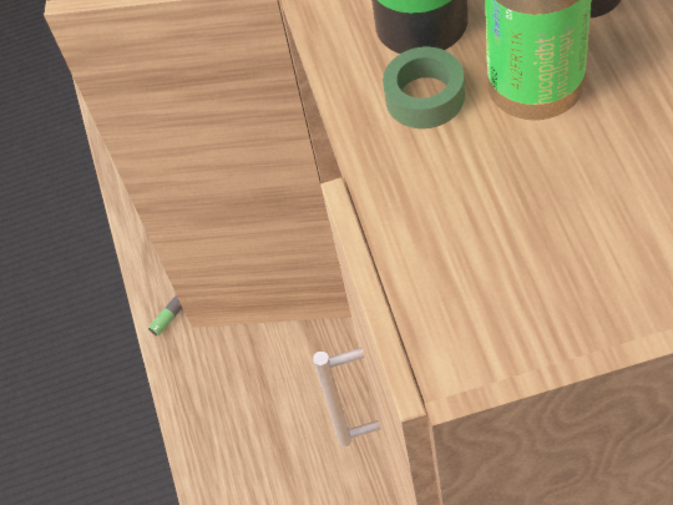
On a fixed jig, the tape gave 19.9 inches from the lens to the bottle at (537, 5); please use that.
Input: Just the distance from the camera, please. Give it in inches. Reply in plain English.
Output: 19.9 inches, going by the figure you gave.
